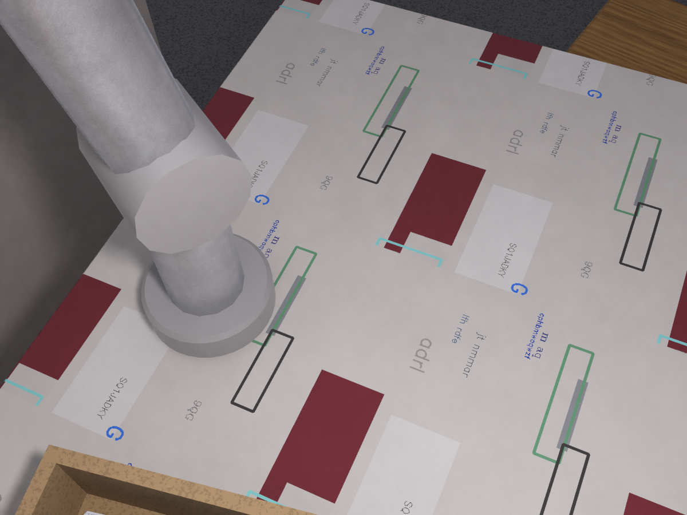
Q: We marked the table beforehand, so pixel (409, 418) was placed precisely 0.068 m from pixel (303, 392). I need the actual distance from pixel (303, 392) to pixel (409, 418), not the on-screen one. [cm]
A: 6.8 centimetres.
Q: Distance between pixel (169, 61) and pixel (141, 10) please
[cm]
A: 63.7 centimetres.
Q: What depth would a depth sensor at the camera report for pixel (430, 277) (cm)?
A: 54.4 centimetres.
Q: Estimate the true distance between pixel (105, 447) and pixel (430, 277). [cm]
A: 23.7 centimetres.
